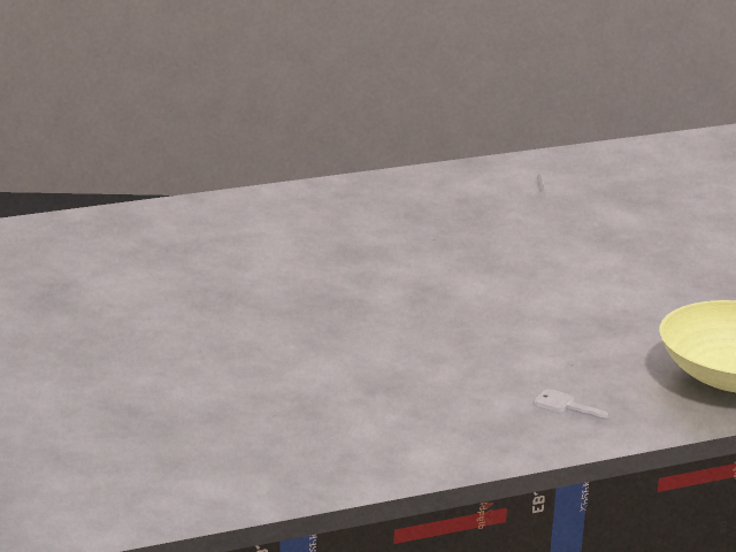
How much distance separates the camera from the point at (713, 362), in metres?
1.99 m
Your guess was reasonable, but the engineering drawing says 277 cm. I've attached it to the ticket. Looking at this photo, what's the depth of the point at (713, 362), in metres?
2.77 m
